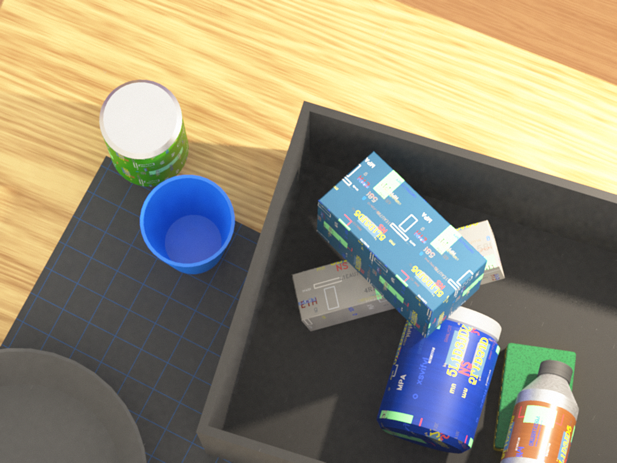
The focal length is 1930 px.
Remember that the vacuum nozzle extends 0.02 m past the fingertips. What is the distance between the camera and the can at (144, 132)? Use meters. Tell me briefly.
1.72 m, roughly.
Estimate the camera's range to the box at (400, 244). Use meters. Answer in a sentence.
It's 1.65 m away.
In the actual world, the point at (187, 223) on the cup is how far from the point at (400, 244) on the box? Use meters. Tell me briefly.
approx 0.25 m
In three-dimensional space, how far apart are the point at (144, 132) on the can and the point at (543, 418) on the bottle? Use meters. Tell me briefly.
Estimated: 0.43 m.
